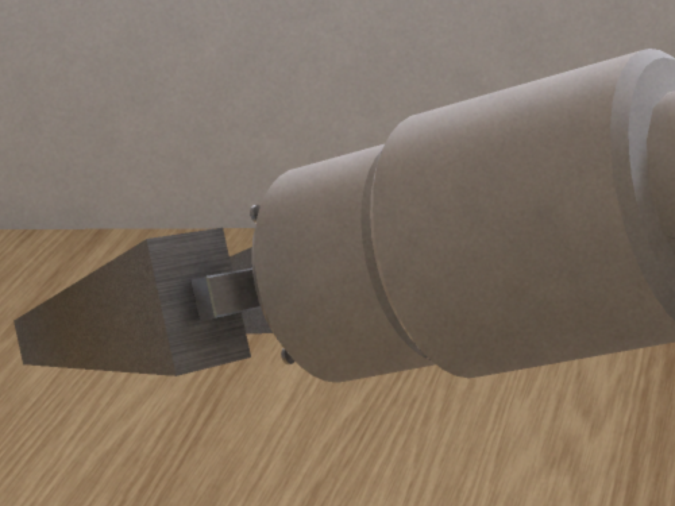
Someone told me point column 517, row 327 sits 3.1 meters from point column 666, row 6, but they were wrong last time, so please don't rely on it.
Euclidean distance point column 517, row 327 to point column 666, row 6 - 2.23 meters
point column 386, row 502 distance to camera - 2.07 meters
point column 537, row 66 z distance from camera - 2.63 meters
